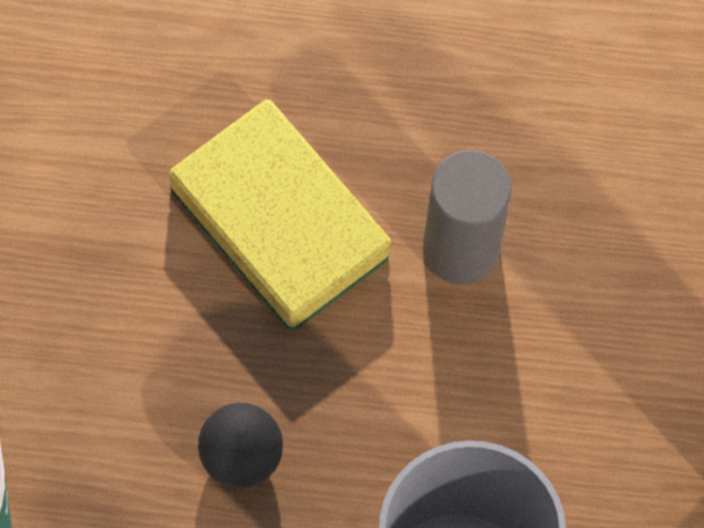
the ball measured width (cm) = 4
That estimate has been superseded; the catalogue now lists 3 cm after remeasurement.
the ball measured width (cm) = 3
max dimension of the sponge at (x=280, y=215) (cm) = 7
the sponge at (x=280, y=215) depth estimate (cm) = 152
